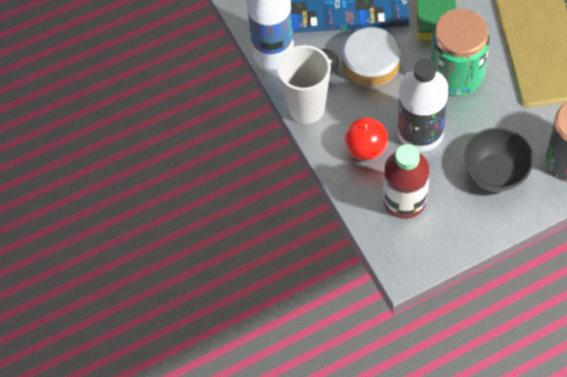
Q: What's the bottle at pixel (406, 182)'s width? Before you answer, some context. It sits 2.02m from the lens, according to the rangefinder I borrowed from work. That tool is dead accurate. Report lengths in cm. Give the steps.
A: Distance from the camera: about 202.0 cm (as stated)
Endpoints: (383, 181), (427, 181)
Span in pixels = 427 - 383 = 44 px
Focal length: about 1400 px
Actual span = distance from the camera * span in pixels / focal length = 202.0 * 44 / 1400 = 6.3 cm
